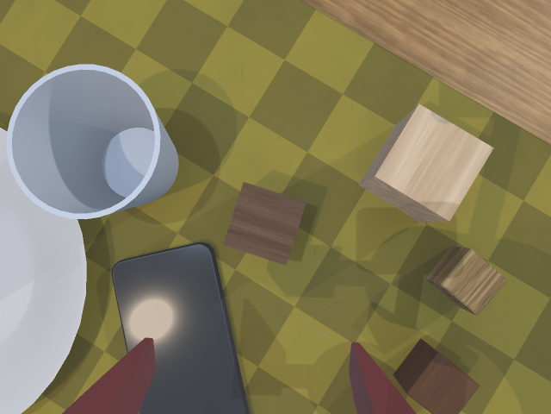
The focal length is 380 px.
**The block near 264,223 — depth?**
Roughly 239 mm.

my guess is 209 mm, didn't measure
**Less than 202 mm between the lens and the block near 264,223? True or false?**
False

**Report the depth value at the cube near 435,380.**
The depth is 240 mm.

